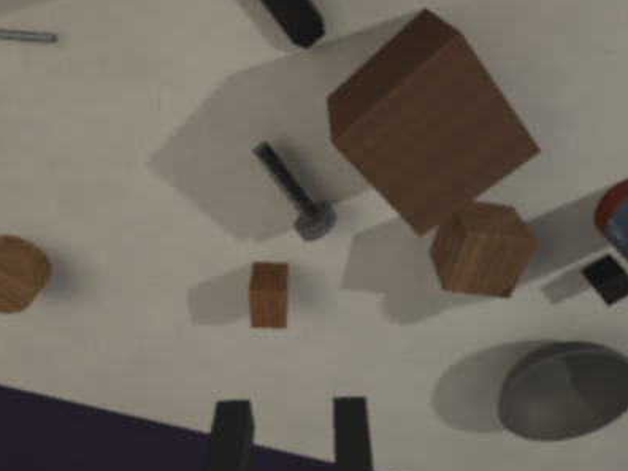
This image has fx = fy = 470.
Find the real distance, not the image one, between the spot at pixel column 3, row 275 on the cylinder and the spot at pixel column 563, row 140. 12.5 inches
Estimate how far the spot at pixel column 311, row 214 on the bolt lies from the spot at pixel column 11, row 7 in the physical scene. 6.6 inches
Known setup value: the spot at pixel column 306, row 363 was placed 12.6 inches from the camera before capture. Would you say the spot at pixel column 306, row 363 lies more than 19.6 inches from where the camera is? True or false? False
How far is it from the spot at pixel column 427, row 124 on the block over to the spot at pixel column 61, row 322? 10 inches
